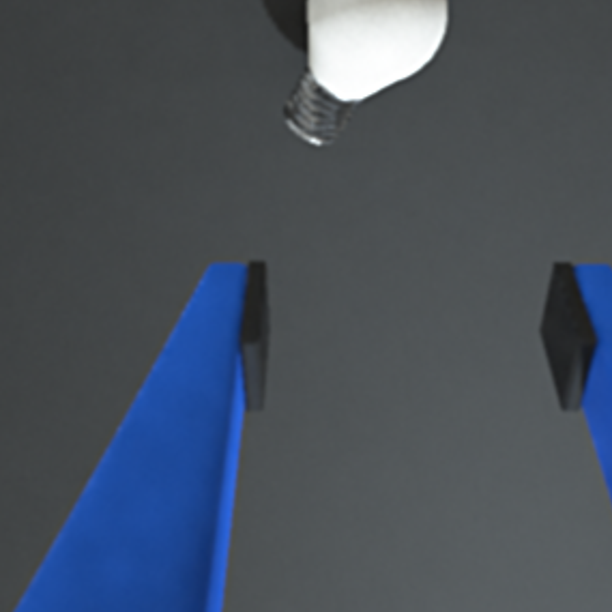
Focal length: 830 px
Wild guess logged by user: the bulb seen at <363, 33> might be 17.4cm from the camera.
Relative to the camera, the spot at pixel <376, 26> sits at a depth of 14.7cm.
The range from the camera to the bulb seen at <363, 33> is 14.8cm.
